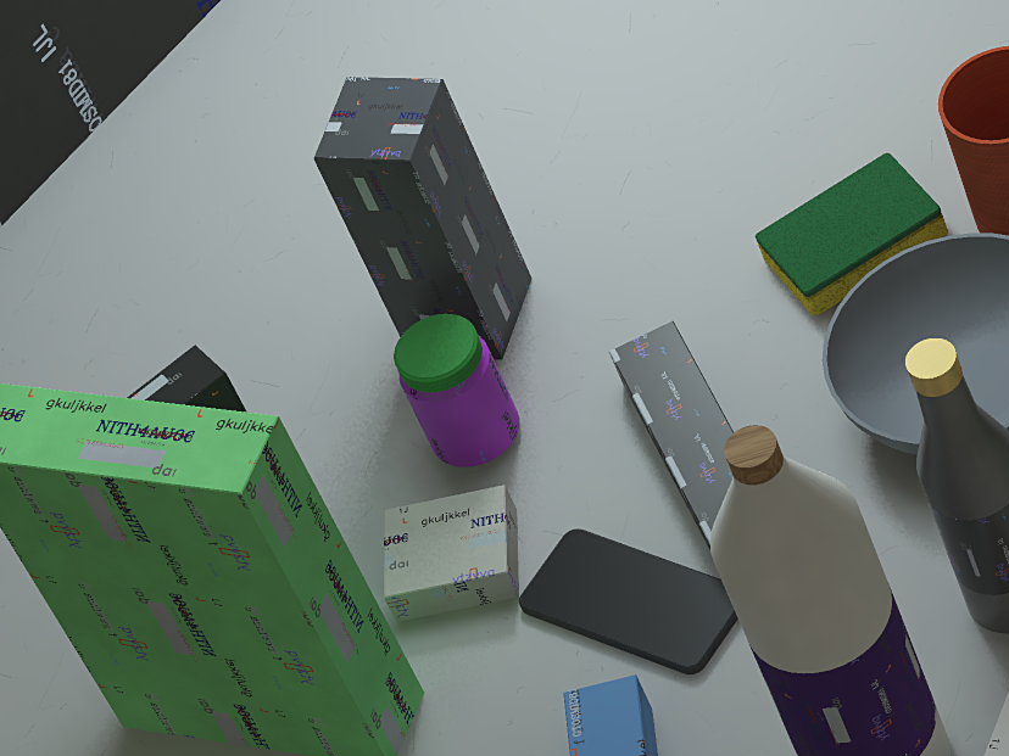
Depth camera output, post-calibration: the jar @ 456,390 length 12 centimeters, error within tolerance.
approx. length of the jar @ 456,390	12 centimeters.
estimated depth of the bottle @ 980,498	319 centimeters.
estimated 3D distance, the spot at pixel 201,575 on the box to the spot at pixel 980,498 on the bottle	54 centimeters.
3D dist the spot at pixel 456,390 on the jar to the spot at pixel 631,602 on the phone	21 centimeters.
